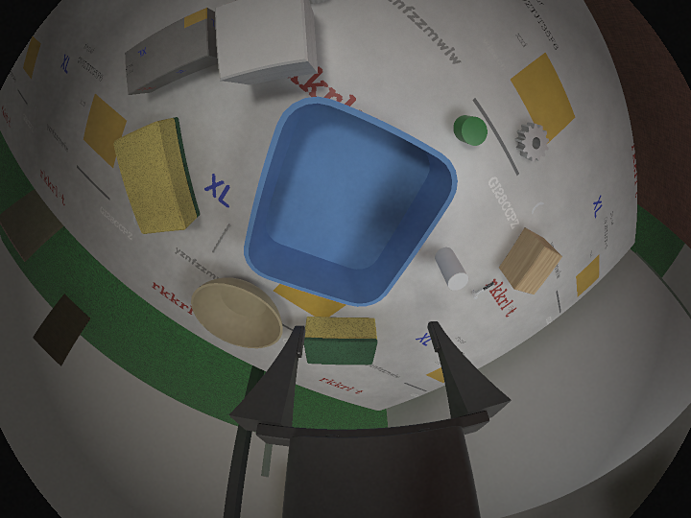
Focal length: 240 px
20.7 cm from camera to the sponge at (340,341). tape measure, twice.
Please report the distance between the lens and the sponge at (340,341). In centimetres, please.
20.7 cm
